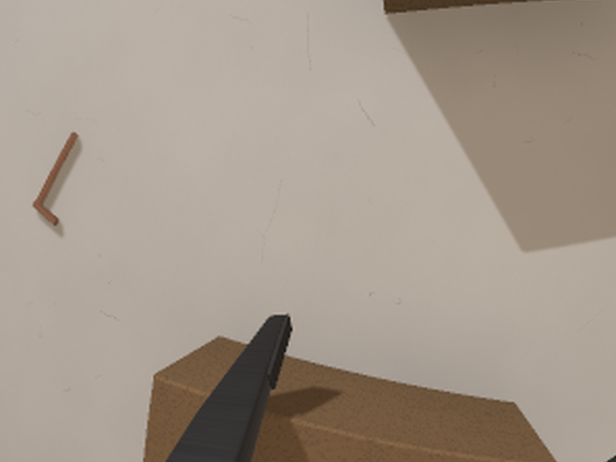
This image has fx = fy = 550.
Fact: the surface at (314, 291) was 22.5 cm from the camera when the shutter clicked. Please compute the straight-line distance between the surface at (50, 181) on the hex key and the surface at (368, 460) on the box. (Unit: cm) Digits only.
18.3
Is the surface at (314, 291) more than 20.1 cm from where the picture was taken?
yes
